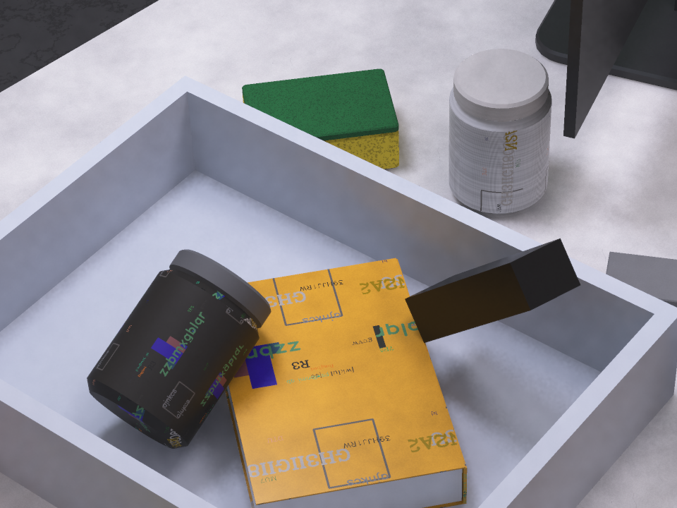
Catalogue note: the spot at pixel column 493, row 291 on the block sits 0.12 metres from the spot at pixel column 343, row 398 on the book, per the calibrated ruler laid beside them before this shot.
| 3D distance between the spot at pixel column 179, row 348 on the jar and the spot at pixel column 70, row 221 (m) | 0.19 |
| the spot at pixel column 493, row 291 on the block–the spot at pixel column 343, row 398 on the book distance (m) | 0.12 |
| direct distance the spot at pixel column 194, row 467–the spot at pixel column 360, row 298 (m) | 0.16 |
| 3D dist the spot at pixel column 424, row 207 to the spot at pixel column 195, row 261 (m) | 0.17 |
